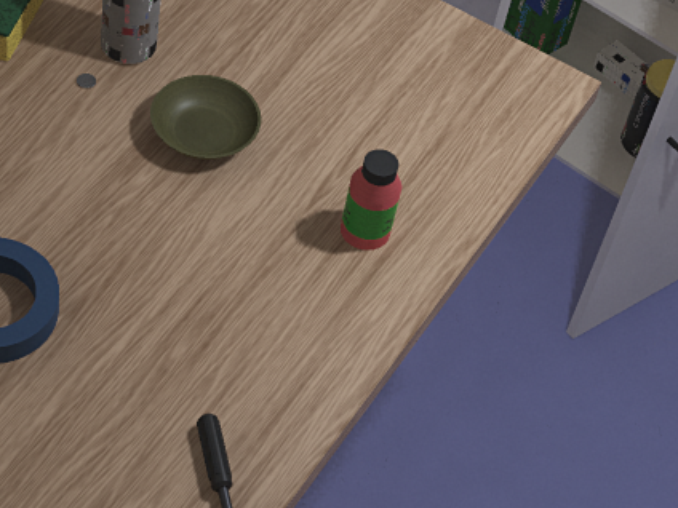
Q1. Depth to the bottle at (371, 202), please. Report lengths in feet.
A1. 5.2 ft.

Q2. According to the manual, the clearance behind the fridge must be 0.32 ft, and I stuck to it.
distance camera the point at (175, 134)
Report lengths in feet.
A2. 5.5 ft.

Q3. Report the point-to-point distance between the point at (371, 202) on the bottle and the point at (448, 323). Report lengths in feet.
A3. 3.2 ft.

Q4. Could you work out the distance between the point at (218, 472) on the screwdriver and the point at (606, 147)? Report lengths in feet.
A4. 4.8 ft.

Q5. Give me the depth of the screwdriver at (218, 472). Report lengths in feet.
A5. 4.8 ft.

